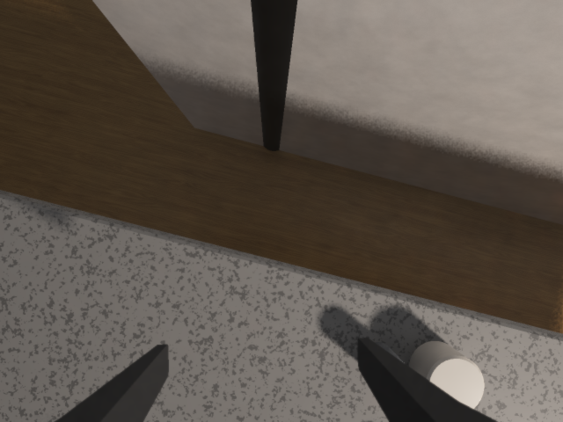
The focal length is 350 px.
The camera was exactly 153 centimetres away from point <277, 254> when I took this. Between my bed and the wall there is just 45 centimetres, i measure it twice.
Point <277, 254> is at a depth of 153 centimetres.
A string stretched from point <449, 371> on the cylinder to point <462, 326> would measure 5 centimetres.
